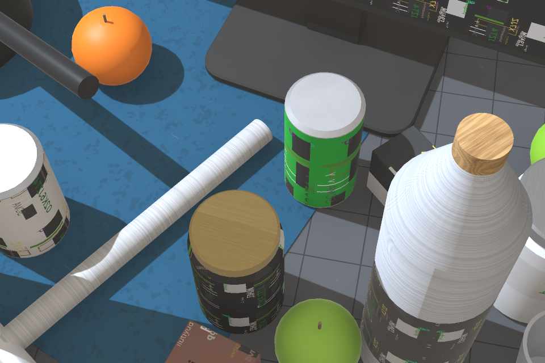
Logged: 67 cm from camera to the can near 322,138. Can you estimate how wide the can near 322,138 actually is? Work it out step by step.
Depth ≈ 67.0 cm (given)
Opposite edges: (284, 139), (361, 139)
Span in the image = 361 - 284 = 77 px
Focal length ≈ 870 px
True span = depth · span in the image / focal length = 67.0 · 77 / 870 = 5.9 cm
